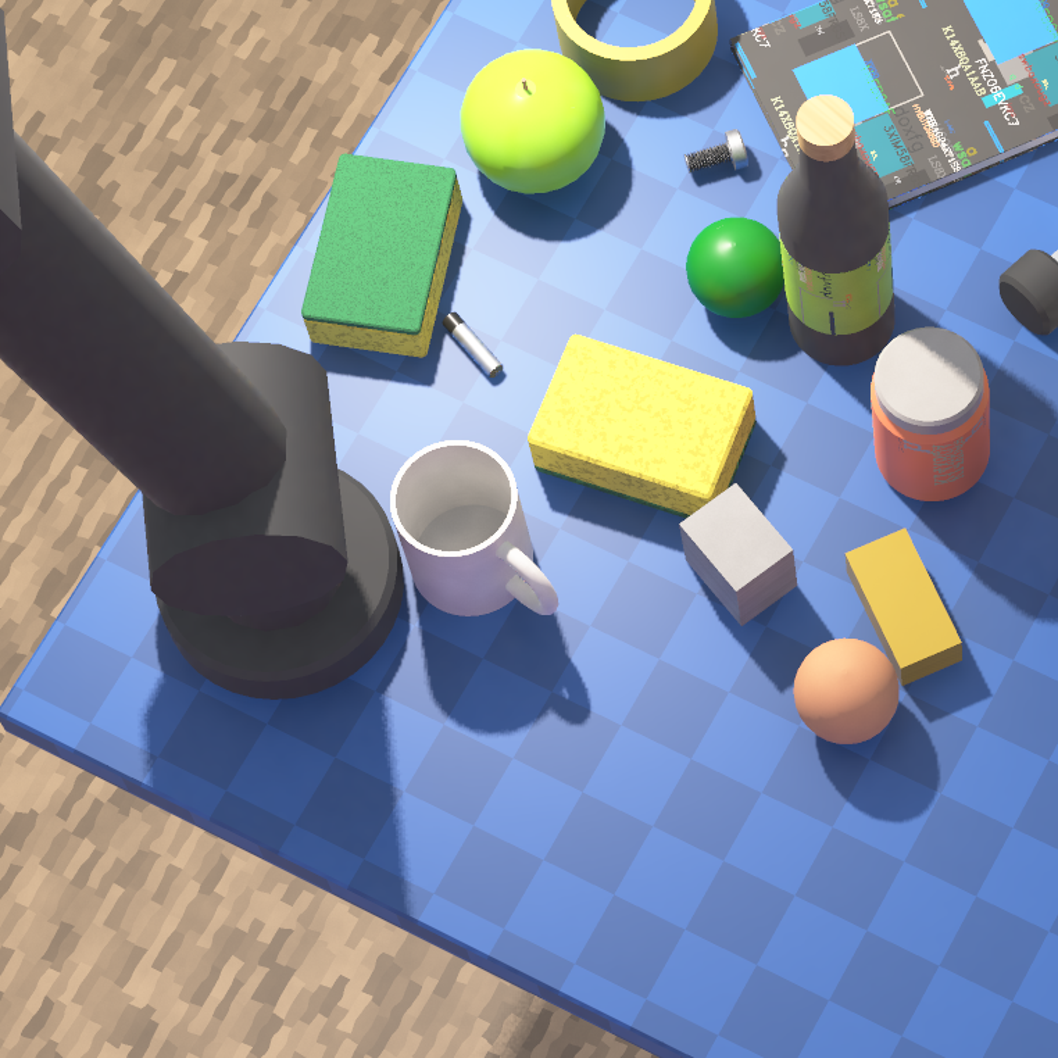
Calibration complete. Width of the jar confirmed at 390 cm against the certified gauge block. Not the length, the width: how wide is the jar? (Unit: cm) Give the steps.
390 cm can't be right, so I'll go by the picture.
Distance ≈ 231.7 cm
Opposite edges: (872, 414), (989, 414)
Size in pixels = 989 - 872 = 117 px
Focal length ≈ 4310 px
Actual size = distance · size in pixels / focal length = 231.7 · 117 / 4310 = 6.3 cm
